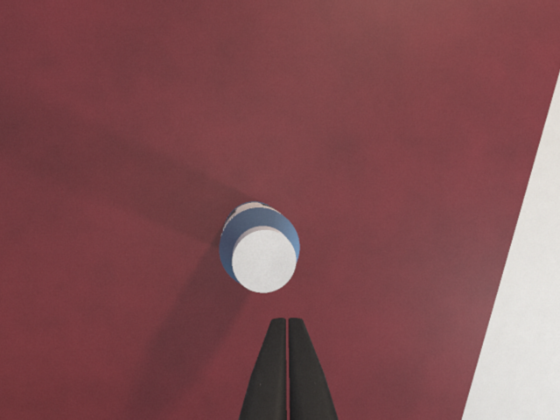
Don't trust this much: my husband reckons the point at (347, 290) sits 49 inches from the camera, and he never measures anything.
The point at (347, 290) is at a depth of 10 inches.
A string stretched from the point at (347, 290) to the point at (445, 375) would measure 5 inches.
